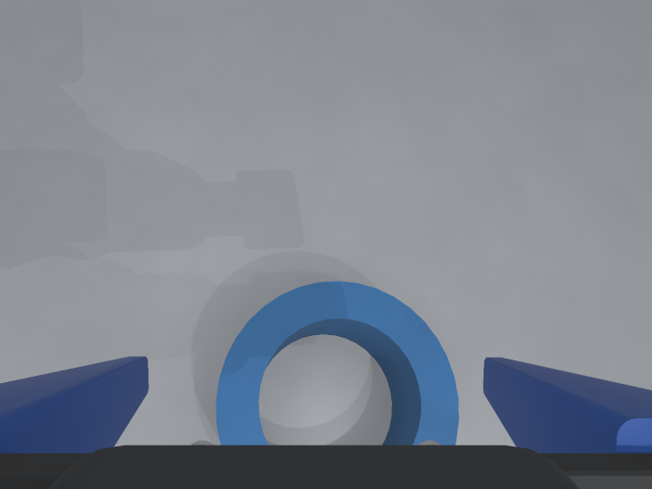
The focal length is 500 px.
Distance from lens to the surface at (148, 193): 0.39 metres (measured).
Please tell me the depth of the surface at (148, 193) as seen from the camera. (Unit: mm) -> 390 mm
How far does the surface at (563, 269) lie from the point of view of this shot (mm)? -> 428 mm
